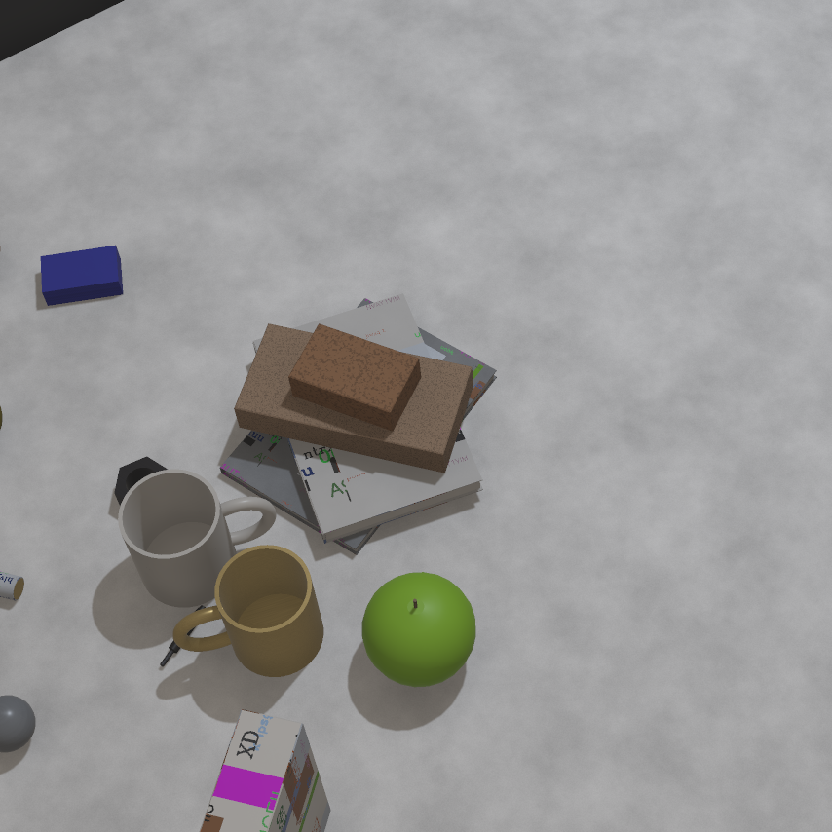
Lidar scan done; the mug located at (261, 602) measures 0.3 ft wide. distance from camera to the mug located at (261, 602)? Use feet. 4.7 ft
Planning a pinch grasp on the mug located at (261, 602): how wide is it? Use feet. 0.3 ft
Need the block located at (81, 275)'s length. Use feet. 0.2 ft
